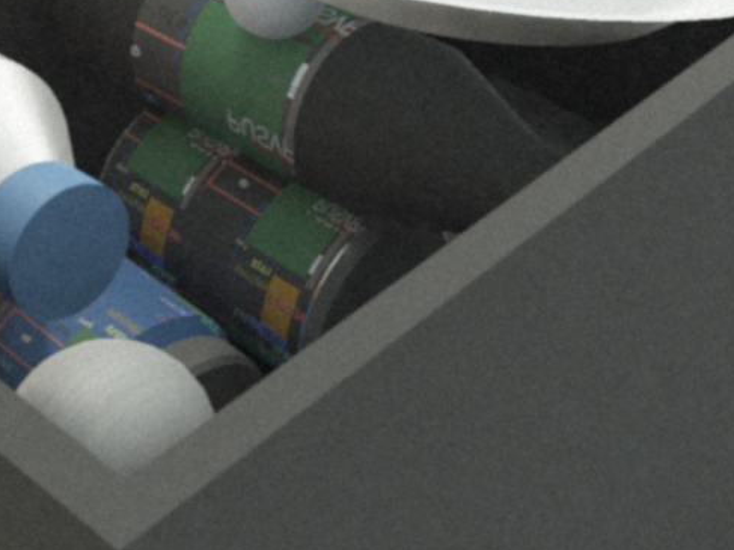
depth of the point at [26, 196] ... 297 mm
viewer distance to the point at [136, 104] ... 608 mm
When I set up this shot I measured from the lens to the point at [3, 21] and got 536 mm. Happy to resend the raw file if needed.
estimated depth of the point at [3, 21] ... 536 mm
